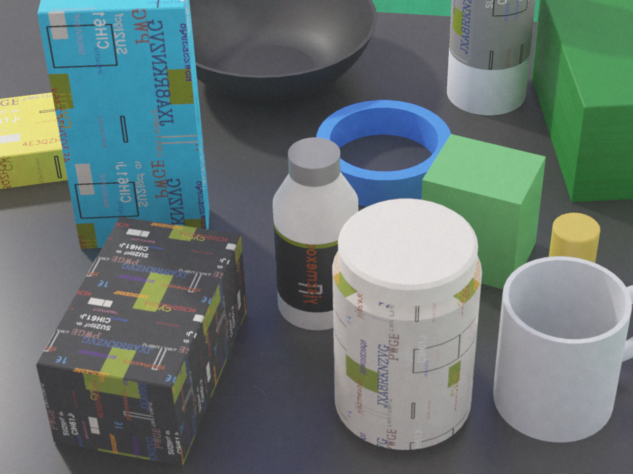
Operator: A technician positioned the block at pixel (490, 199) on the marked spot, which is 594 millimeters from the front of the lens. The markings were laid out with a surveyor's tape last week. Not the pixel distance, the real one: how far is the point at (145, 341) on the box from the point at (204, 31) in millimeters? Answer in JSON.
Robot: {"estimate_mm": 298}
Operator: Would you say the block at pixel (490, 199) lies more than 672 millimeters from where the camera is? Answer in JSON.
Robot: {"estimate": false}
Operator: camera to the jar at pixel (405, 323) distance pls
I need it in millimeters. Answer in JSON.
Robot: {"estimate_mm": 496}
